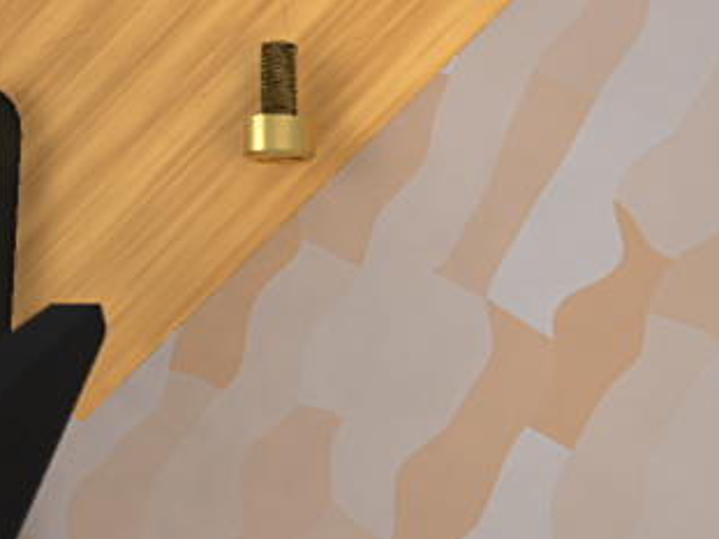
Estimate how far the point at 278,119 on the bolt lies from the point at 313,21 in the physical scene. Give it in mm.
43 millimetres
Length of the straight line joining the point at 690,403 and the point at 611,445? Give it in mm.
26 millimetres
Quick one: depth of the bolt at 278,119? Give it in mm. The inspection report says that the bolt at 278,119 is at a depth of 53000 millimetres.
I think there's been a mix-up: it looks like 230 millimetres, not 53000 millimetres.
